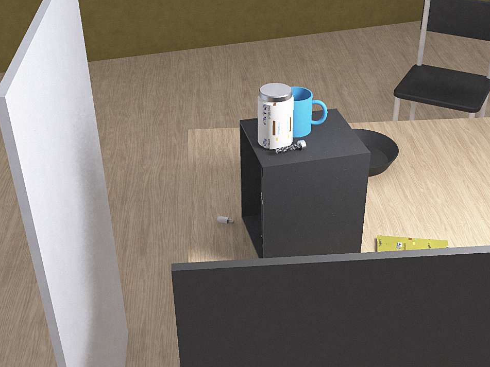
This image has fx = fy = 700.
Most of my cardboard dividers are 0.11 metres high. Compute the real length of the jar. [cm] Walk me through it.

Distance ≈ 157.0 cm
Edge pixels: (275, 83), (275, 148)
Span in the image = 148 - 83 = 65 px
True span = distance · span in the image / focal length = 157.0 · 65 / 700 = 14.6 cm
